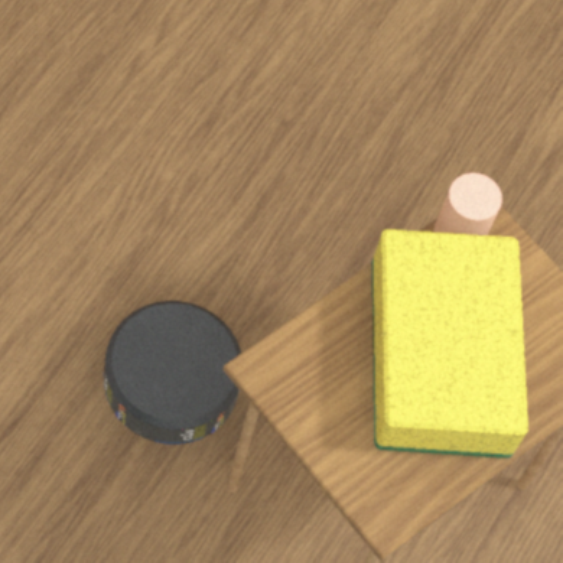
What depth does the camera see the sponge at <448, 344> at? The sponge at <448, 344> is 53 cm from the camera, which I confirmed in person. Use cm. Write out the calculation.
Distance from the camera ≈ 53.0 cm (as stated)
There's nothing to calculate: the depth is 53.0 cm.
